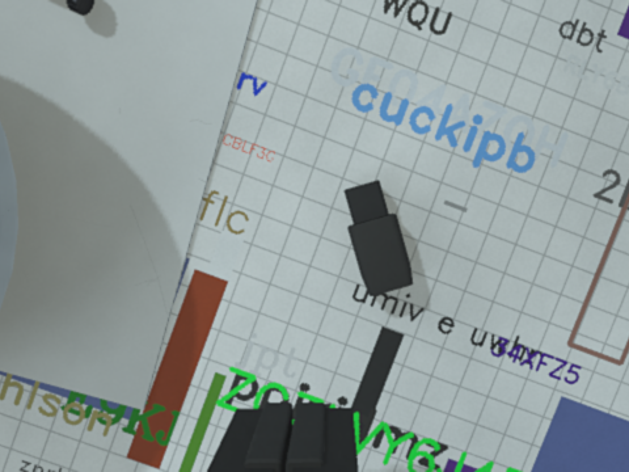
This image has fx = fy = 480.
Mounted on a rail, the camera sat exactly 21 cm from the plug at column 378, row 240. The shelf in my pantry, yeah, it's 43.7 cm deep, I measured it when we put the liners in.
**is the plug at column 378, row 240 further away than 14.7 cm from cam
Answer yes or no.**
yes

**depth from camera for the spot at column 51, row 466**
23.9 cm

